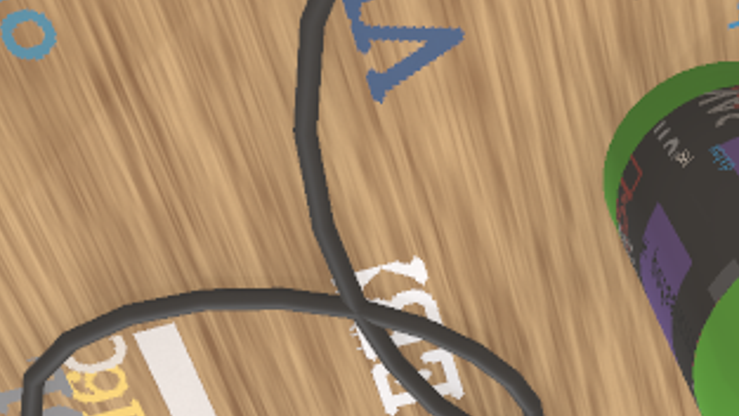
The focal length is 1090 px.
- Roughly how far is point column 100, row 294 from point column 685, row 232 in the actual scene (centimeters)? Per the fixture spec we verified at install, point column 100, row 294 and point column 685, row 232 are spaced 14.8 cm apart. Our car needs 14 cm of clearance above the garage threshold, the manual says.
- 14.8 cm
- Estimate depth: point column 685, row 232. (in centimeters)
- 20.6 cm
